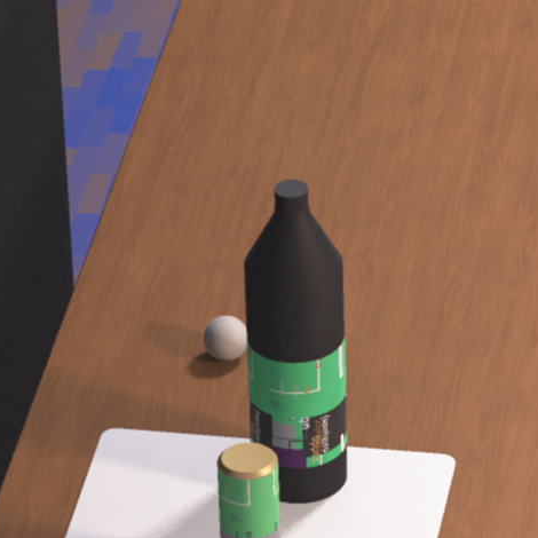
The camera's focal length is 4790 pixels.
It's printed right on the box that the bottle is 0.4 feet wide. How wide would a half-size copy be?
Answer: 0.2 feet
